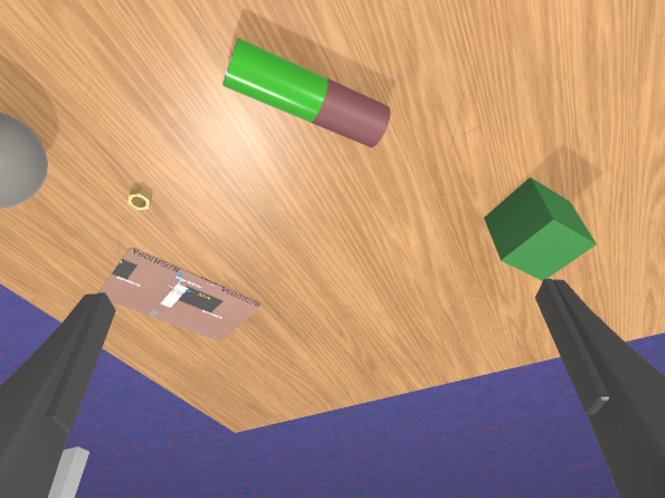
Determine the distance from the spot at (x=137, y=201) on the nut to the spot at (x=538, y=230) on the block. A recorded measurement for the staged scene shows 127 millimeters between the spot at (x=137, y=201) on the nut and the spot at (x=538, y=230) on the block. 127 millimeters.
